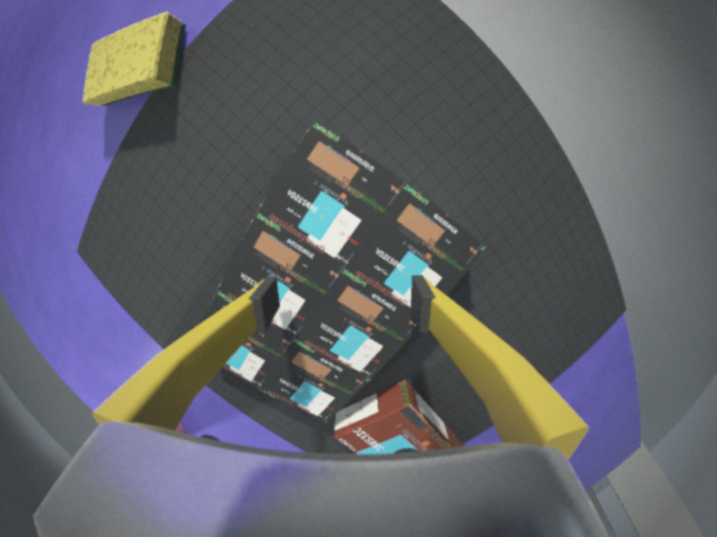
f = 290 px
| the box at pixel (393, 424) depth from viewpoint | 22.1 centimetres. |
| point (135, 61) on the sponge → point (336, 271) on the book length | 21.7 centimetres. |
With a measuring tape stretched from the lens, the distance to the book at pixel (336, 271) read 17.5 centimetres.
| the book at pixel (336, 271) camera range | 17.5 centimetres. |
